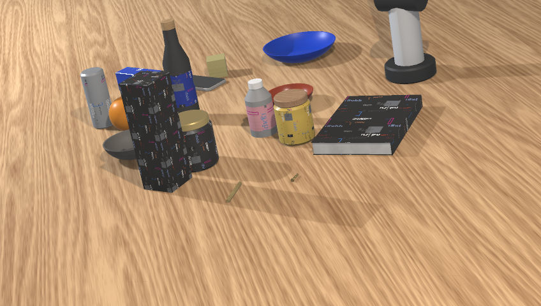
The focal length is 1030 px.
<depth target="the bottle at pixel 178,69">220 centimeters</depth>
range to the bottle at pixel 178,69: 220 centimeters
